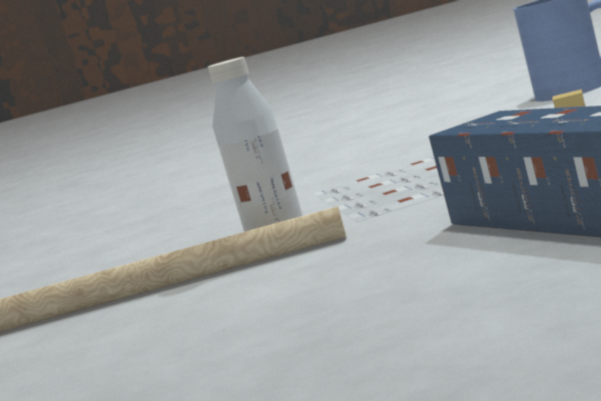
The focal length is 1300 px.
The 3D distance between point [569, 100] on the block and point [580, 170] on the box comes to 55.2 cm.
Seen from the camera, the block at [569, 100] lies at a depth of 135.2 cm.
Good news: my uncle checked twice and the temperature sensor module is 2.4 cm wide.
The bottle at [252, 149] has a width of 5 cm.
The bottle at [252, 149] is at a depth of 103.7 cm.
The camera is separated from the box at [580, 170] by 81.3 cm.
